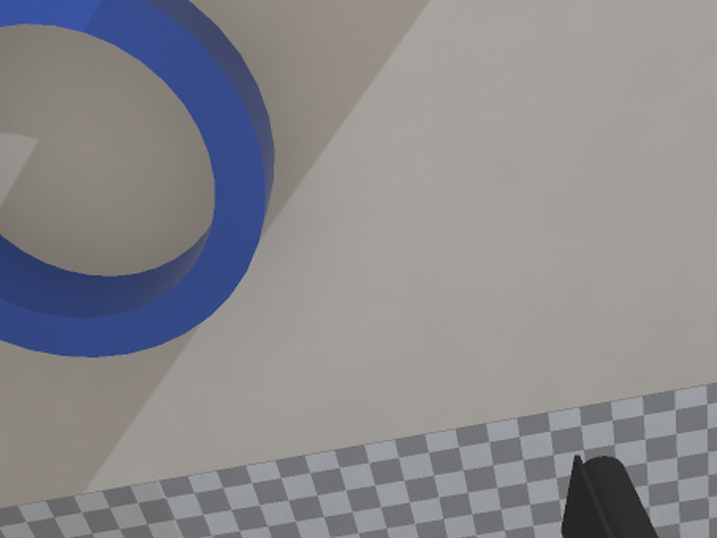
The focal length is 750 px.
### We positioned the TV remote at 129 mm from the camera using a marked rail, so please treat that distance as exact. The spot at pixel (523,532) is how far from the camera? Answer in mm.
The depth is 1338 mm.

